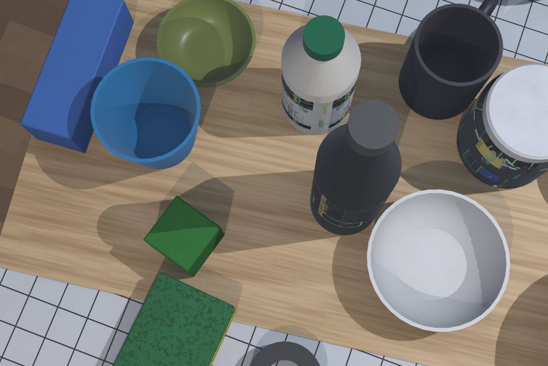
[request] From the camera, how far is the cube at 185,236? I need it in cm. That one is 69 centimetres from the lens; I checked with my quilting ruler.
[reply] 69
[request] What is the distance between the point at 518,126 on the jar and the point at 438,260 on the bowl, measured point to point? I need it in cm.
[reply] 15.4
